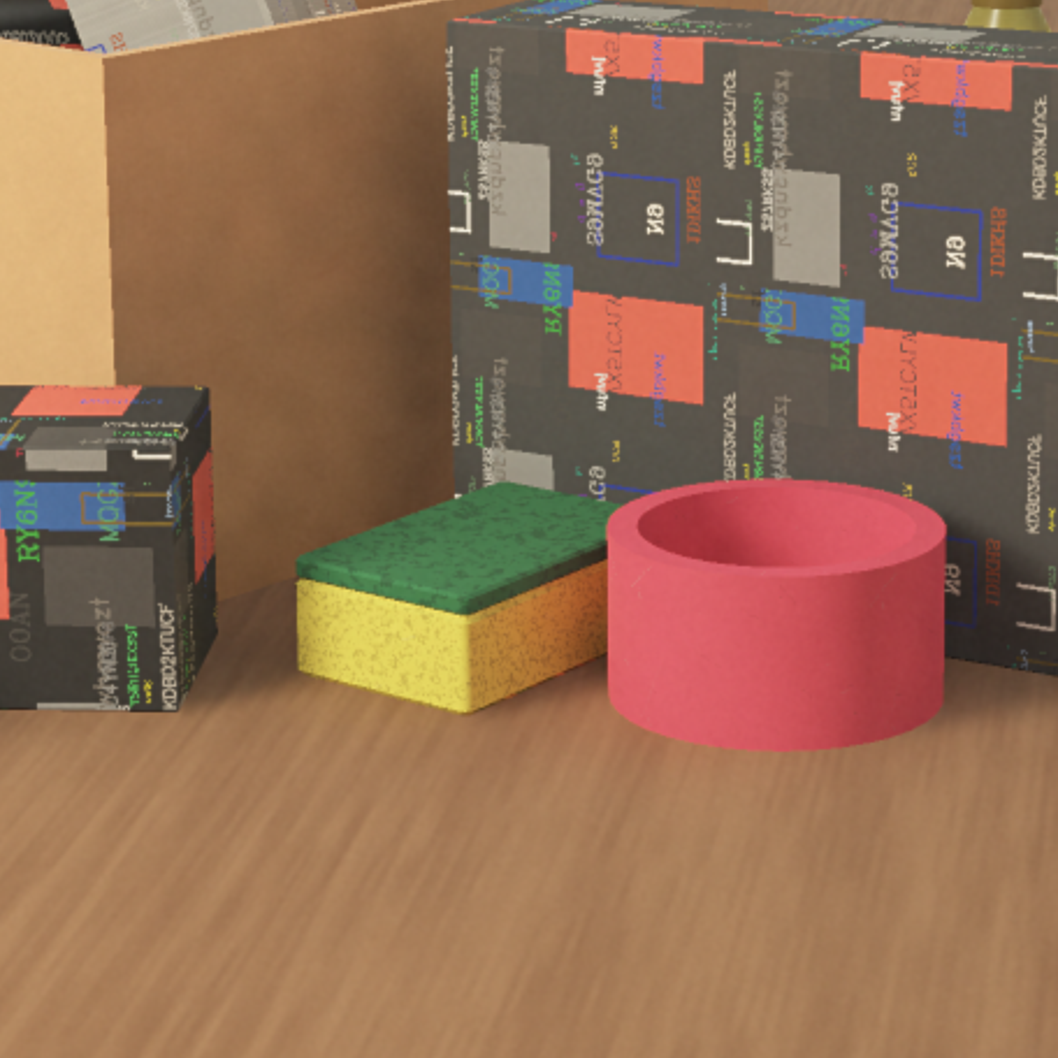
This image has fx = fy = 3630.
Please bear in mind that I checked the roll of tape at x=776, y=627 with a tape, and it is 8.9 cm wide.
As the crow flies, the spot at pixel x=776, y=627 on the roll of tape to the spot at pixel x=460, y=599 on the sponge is 8.7 cm.
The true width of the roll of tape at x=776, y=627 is 8.9 cm.
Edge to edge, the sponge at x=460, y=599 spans 9.1 cm.
